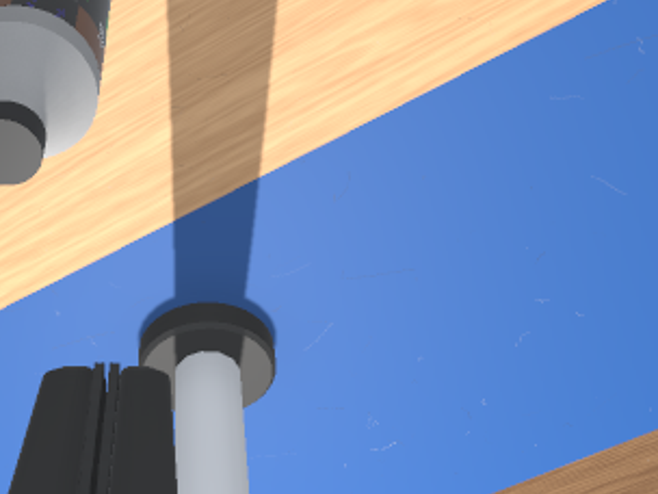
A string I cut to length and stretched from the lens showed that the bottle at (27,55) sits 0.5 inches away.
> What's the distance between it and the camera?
0.5 inches can't be right. It looks like about 13 inches.
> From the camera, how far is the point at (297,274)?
The depth is 22 inches.
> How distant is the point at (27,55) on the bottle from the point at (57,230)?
~8 inches
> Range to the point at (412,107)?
20 inches.
